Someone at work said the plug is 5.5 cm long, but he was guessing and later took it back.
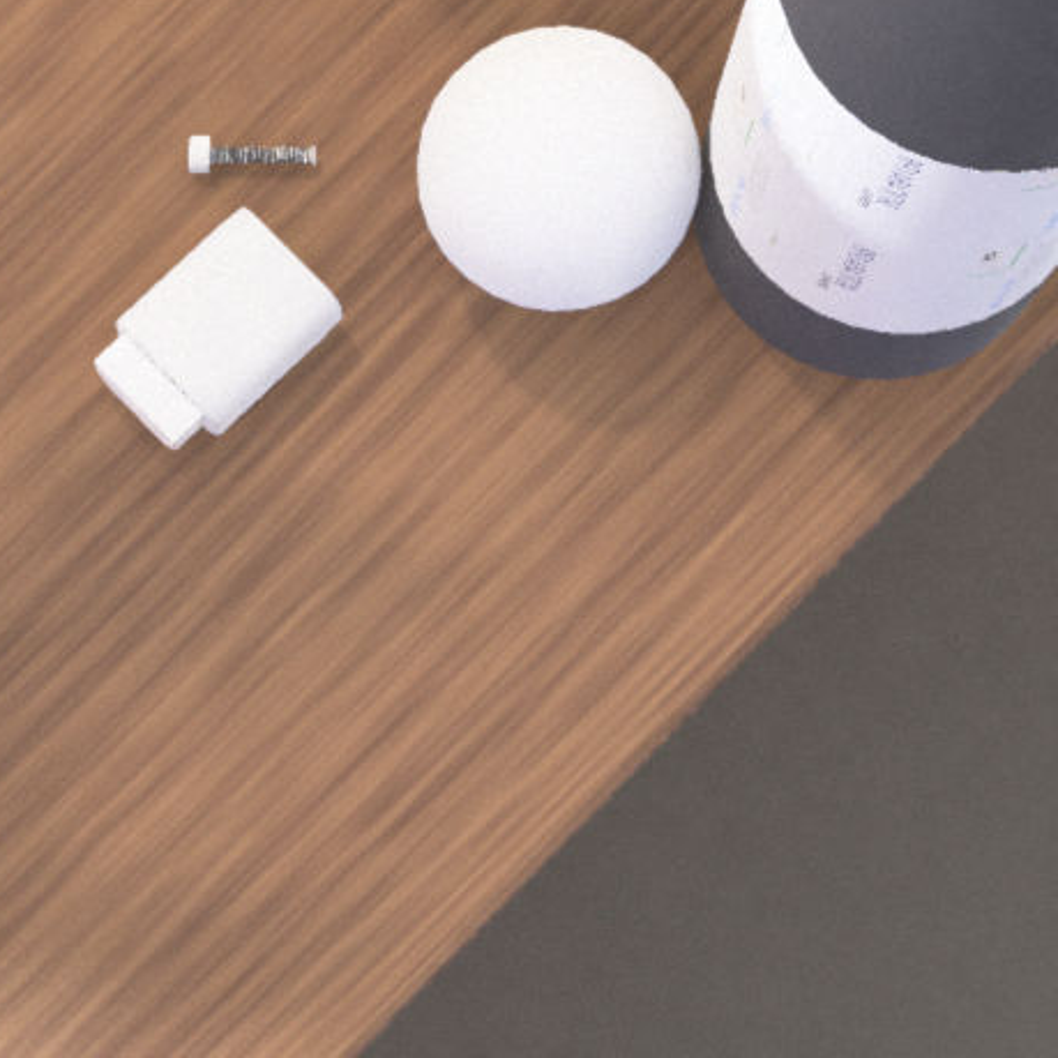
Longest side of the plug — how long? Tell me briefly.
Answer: Along its longest axis, the plug measures 4.5 cm.
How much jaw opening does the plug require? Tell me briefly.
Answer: In reality, the plug is 3 cm wide.
